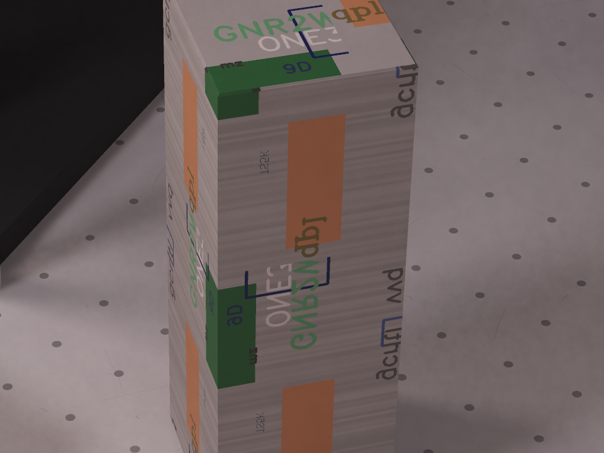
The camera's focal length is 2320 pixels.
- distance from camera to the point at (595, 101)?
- 109.6 cm
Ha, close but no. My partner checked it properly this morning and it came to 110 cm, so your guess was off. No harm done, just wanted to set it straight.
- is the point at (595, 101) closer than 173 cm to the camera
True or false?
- True
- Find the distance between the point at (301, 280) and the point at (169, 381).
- 12.9 cm
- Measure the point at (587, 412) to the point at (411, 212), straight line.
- 14.4 cm
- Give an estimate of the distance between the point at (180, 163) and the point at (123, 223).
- 20.5 cm
